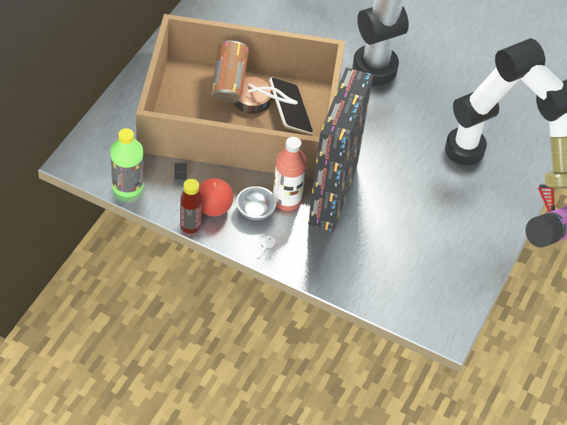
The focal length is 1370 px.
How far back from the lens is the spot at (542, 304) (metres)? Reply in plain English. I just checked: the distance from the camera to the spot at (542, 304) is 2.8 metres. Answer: The camera is 2.8 m from the spot at (542, 304).
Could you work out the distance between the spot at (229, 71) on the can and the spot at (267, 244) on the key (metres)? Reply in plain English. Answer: It comes to 0.31 m.
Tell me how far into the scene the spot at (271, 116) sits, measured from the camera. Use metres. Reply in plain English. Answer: The camera is 2.28 m from the spot at (271, 116).
